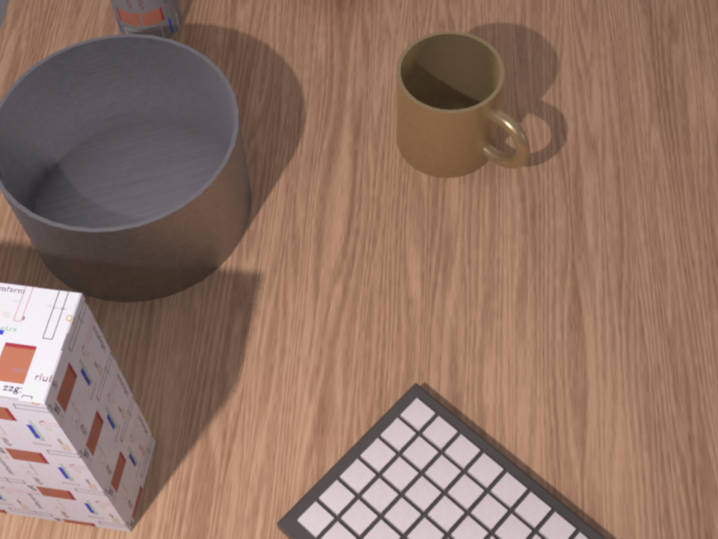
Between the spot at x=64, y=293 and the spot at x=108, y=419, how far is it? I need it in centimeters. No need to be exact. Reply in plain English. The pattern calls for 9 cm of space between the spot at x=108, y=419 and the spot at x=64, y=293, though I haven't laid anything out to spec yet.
~10 cm
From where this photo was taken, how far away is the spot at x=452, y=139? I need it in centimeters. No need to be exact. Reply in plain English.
Close to 79 cm.
